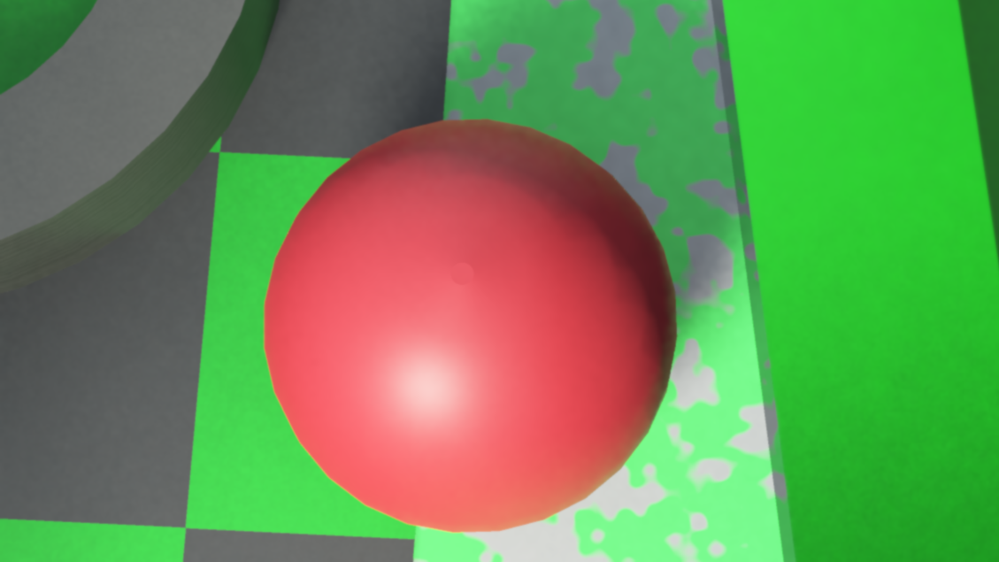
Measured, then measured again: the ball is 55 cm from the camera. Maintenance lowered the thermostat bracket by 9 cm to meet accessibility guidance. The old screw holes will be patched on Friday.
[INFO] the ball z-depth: 55 cm.
